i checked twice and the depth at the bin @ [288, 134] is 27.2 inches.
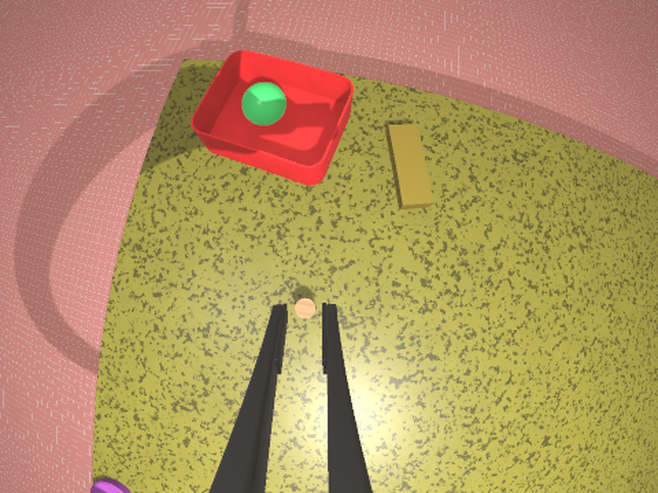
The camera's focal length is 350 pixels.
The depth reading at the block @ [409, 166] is 25.8 inches.
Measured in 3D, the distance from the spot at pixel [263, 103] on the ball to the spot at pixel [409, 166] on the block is 11.8 inches.
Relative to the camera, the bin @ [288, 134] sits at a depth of 27.2 inches.
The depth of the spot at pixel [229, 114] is 27.4 inches.
